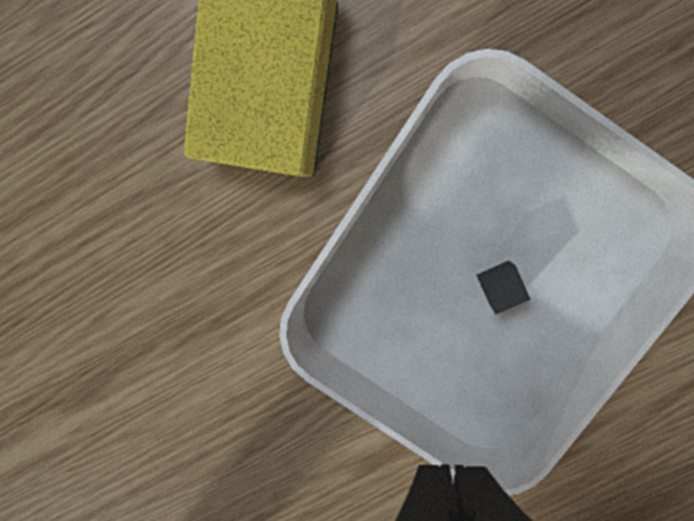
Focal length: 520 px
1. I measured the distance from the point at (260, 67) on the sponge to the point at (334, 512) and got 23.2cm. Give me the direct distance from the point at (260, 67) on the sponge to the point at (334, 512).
From what you told me, 23.2cm.
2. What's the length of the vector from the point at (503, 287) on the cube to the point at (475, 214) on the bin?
It comes to 3.9cm.
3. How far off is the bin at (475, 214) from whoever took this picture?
The depth is 25.5cm.
